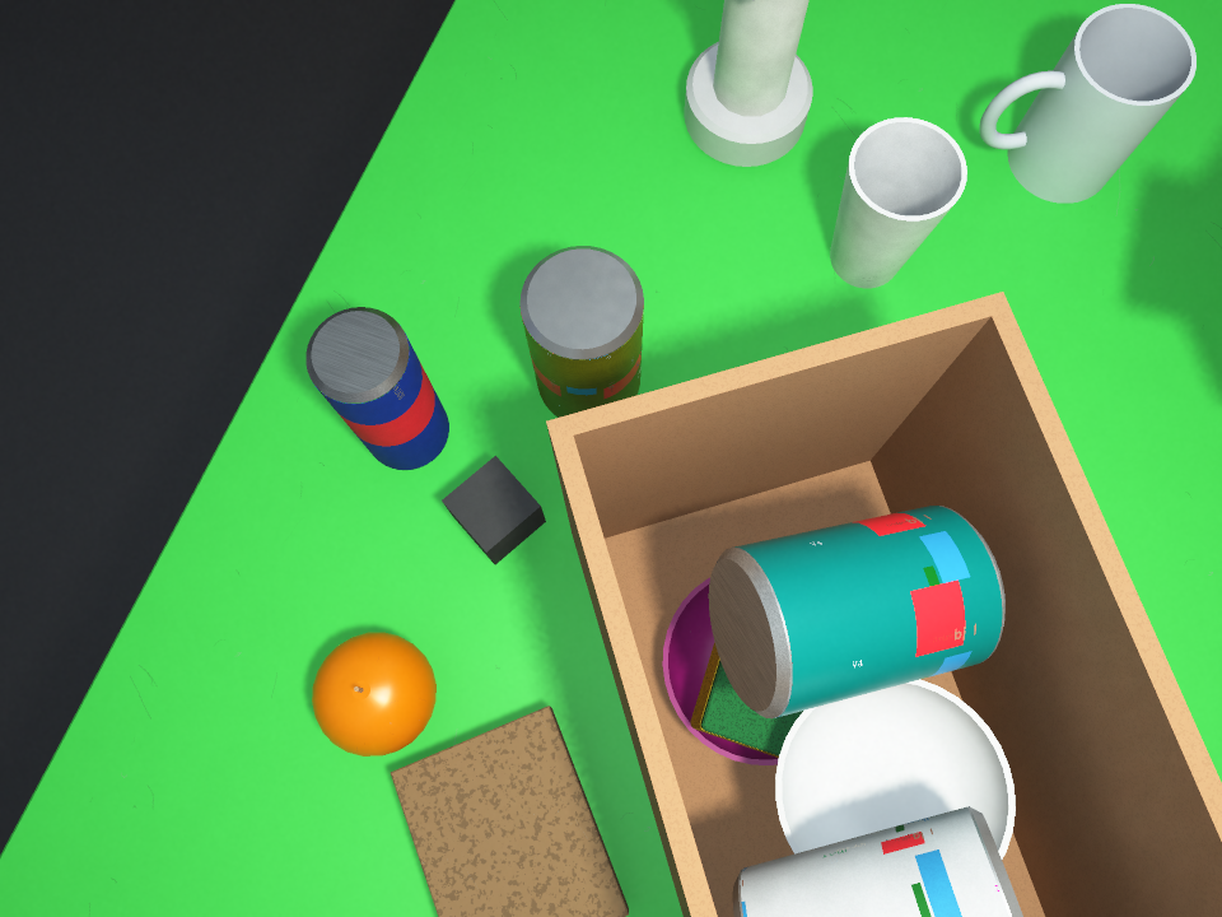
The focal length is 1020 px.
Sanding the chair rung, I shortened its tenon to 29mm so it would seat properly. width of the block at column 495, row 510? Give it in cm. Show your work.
Distance from the camera ≈ 58.8 cm
Opposite edges: (467, 533), (522, 486)
Size in pixels = √((522 − 467)² + (533 − 486)²) = 72 px
Actual size = distance from the camera × size in pixels ÷ focal length = 58.8 × 72 ÷ 1020 = 4.2 cm
